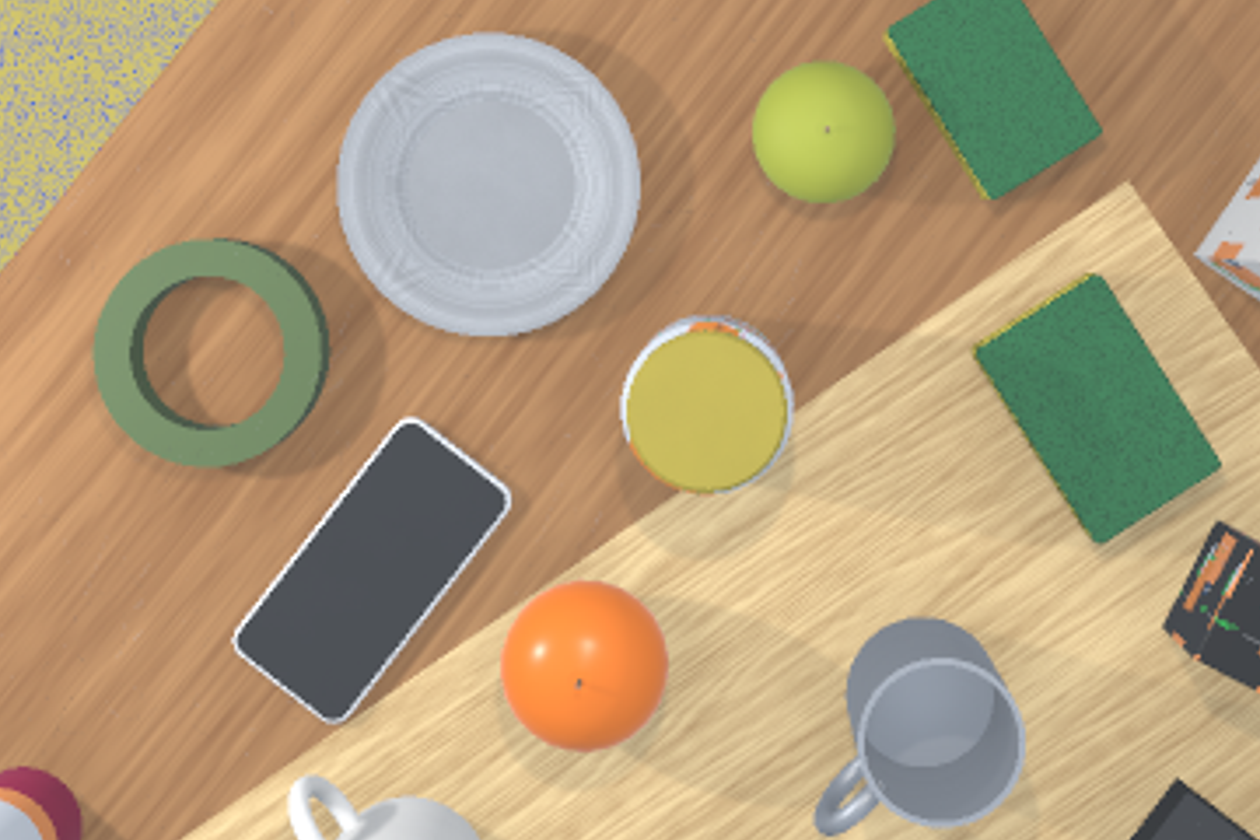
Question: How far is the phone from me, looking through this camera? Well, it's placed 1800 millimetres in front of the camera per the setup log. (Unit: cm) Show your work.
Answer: Distance from the camera = 180.0 cm (as stated)
No estimate is needed, so the answer is 180.0 cm.
